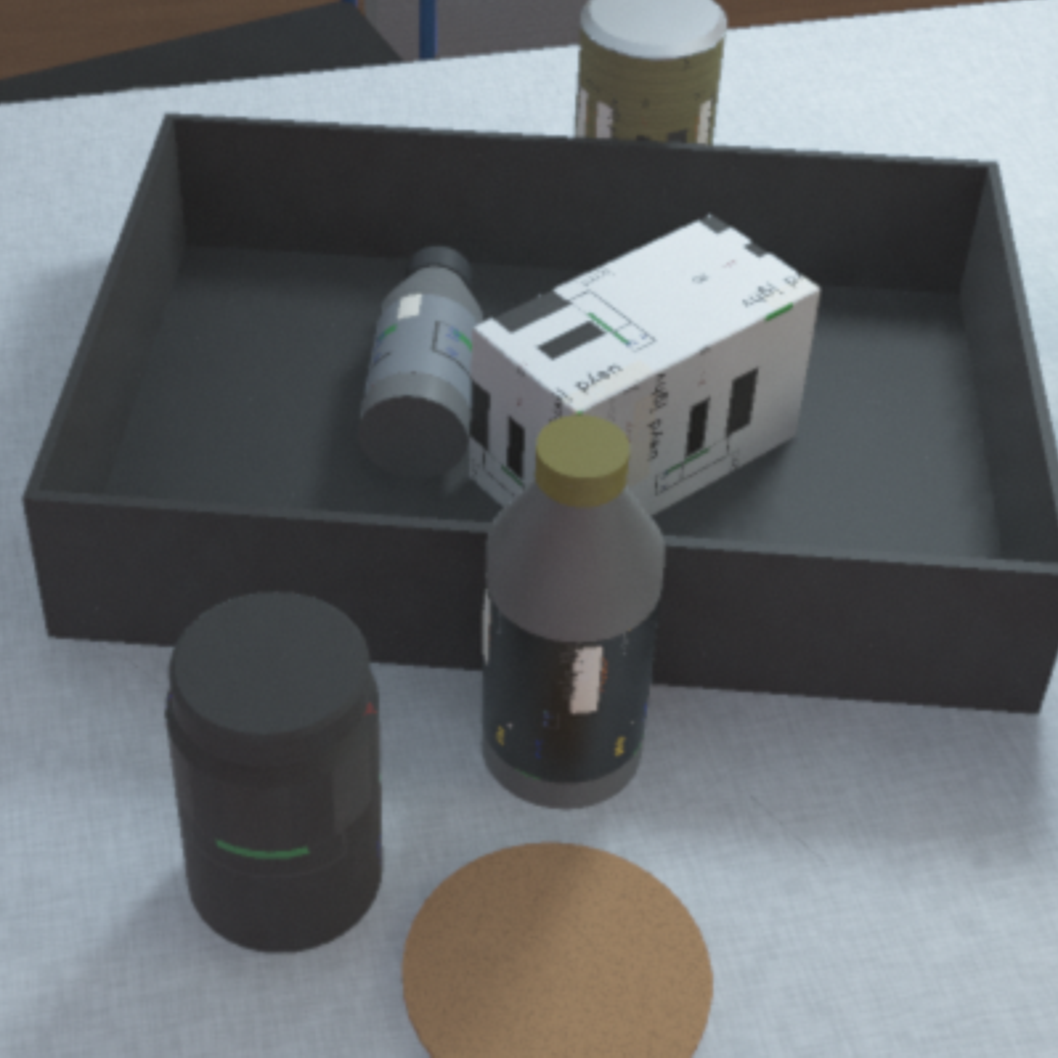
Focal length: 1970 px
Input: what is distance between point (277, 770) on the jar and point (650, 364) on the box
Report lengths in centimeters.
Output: roughly 24.7 centimetres
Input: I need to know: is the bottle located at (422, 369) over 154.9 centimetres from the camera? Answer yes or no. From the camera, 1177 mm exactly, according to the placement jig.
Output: no
